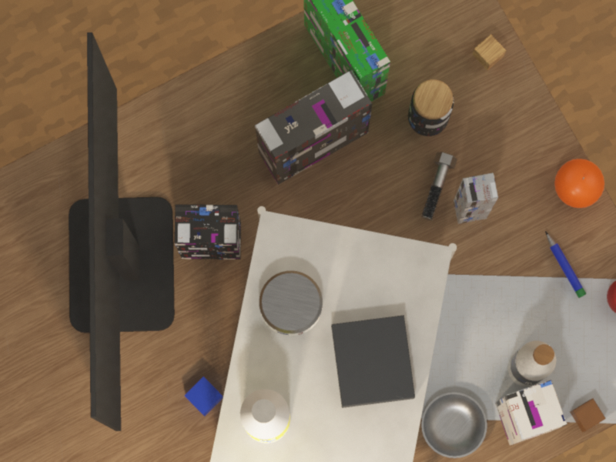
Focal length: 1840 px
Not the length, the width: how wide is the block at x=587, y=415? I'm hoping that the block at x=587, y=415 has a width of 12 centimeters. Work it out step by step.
Distance ~ 291.2 cm
Edges: (576, 422), (599, 408)
Size in the image = sqrt((599 - 576)**2 + (422 - 408)**2) = 27 px
Actual size = distance * size in the image / focal length = 291.2 * 27 / 1840 = 4.3 cm
